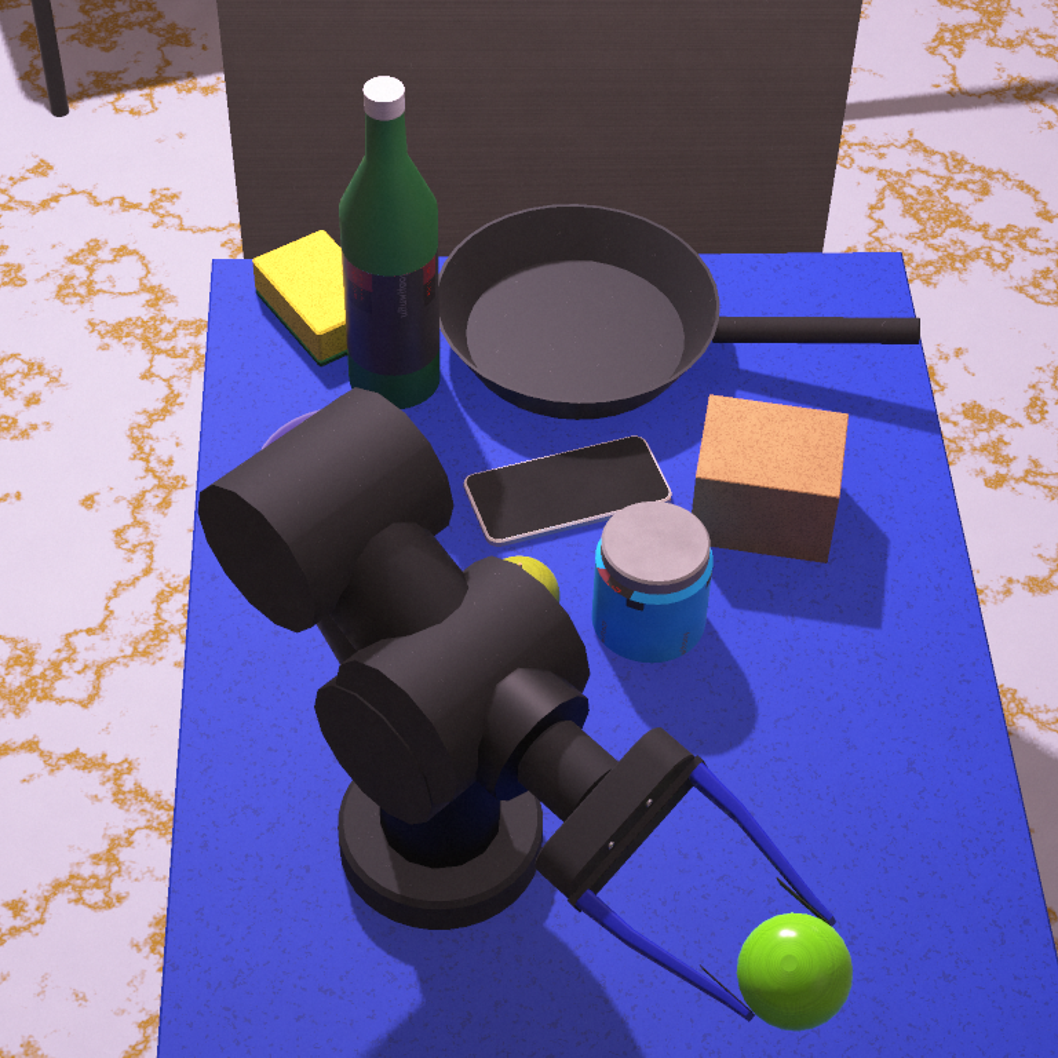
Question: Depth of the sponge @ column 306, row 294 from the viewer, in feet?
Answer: 6.2ft.

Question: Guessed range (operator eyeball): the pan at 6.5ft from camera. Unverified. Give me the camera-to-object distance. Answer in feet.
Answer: 6.3ft.

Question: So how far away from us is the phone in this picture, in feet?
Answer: 5.9ft.

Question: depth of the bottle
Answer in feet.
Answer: 5.7ft.

